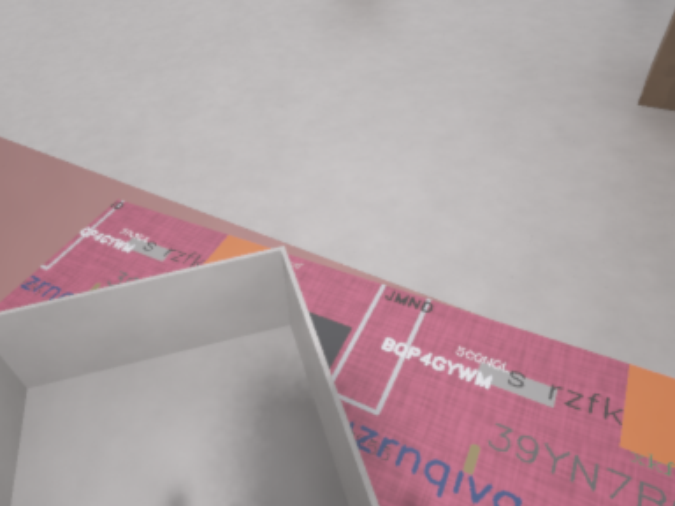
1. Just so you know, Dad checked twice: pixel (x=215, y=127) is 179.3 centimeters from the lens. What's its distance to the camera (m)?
1.793 m
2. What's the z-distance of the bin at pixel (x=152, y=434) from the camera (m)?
0.337 m
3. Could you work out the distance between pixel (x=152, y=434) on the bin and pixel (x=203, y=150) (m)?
1.472 m
